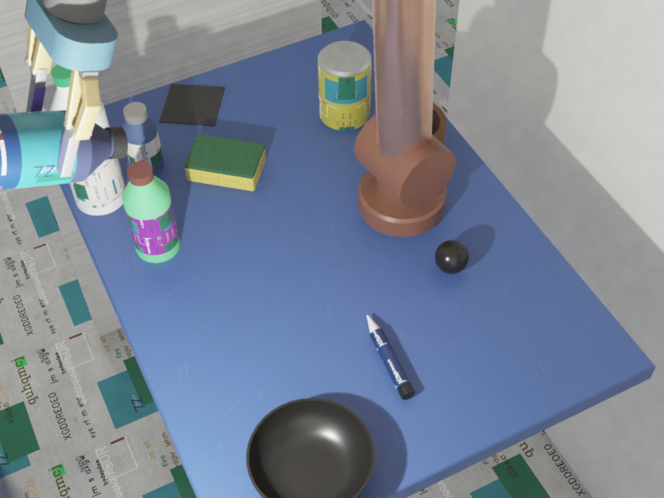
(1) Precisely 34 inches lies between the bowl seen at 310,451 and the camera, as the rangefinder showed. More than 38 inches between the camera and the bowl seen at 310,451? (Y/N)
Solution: N
